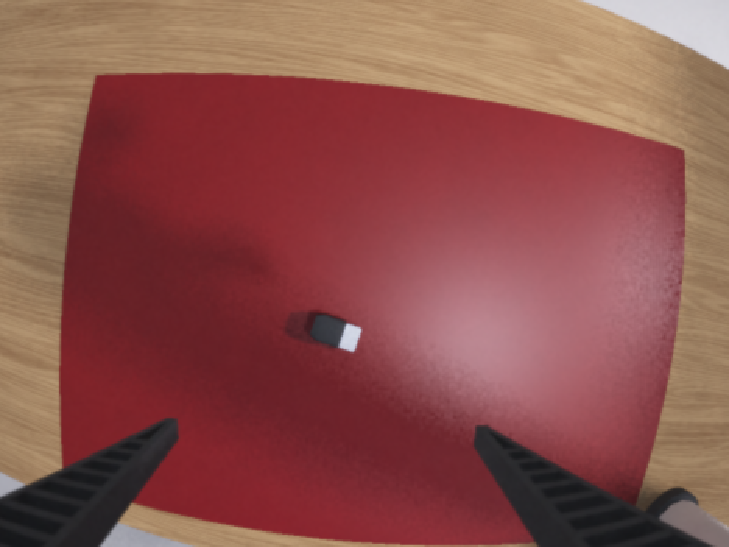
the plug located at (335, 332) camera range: 15.2 inches
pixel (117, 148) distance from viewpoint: 15.3 inches
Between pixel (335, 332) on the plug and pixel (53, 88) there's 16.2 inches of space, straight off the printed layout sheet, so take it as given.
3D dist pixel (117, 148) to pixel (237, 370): 10 inches
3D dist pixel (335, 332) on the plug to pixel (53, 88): 16.2 inches
